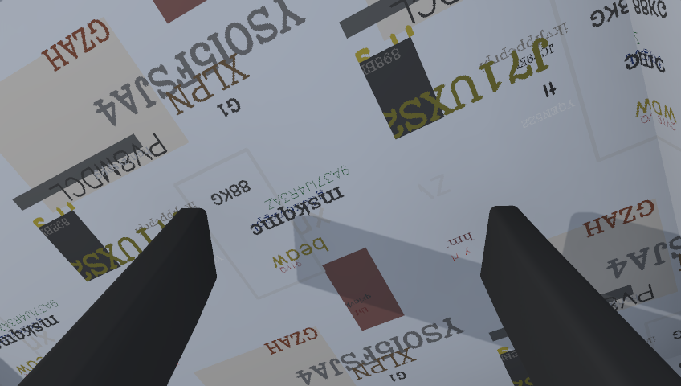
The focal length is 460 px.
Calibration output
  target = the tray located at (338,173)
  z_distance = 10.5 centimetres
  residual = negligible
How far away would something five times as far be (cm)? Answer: 52.5 centimetres
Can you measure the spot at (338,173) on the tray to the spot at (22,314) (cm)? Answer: Roughly 9.8 centimetres
